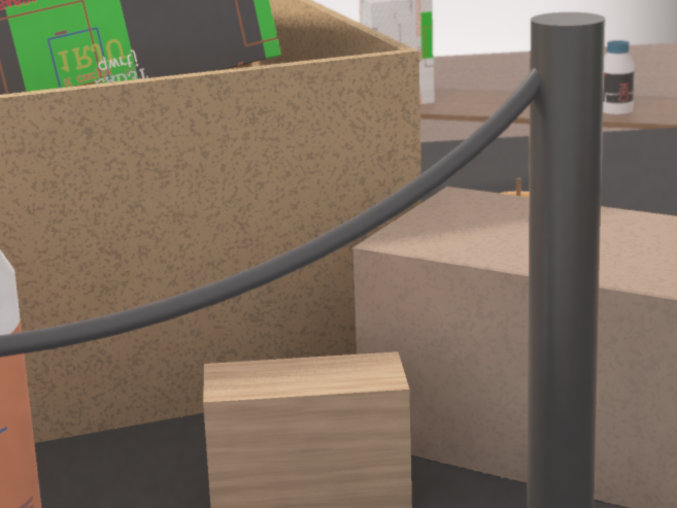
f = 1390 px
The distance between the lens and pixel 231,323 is 67.9 cm.
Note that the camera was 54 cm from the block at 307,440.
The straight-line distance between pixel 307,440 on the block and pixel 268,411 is 2 cm.
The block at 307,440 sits 54 cm from the camera.
